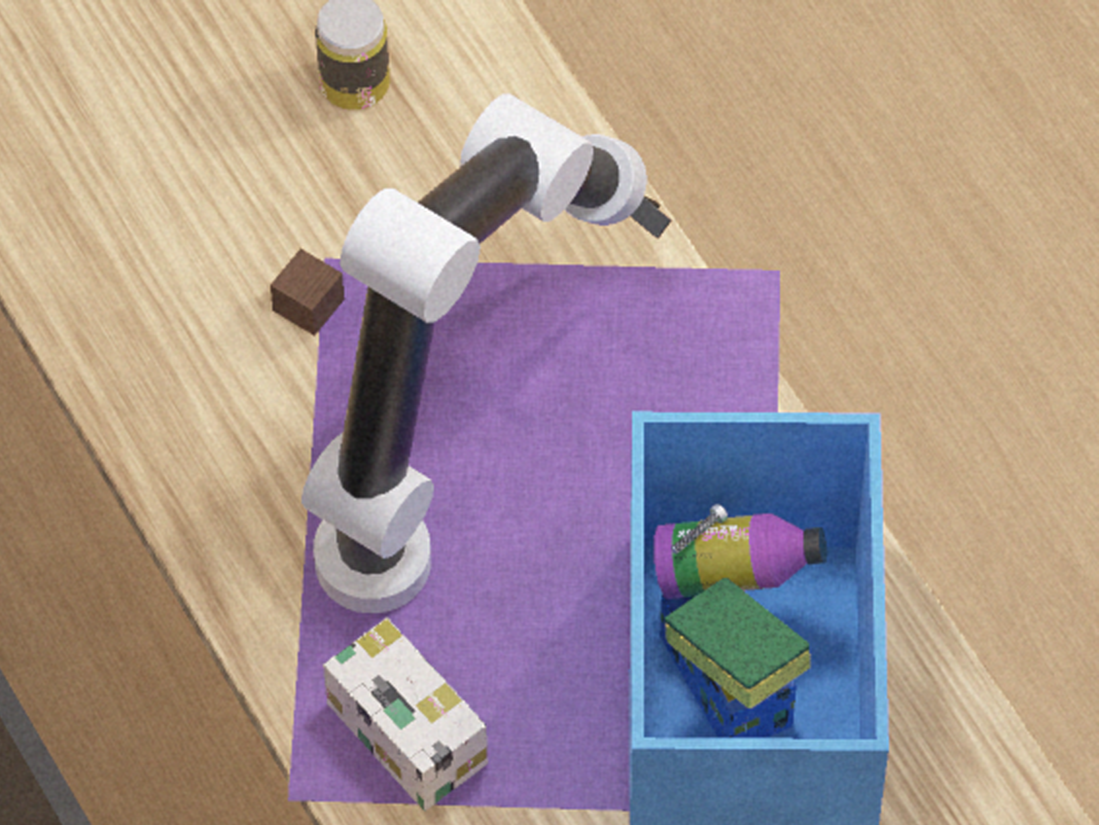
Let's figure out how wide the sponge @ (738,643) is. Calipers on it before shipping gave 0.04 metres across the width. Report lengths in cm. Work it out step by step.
Actual span = 4.0 cm (given)
No estimate is needed, so the answer is 4.0 cm.
